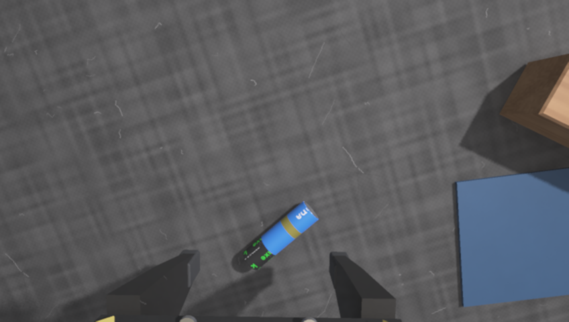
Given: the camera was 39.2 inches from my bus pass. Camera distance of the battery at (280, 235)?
7.3 inches
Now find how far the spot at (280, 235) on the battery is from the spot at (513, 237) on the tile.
5.8 inches
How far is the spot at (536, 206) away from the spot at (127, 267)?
10.4 inches
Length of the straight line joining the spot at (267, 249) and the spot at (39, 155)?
6 inches
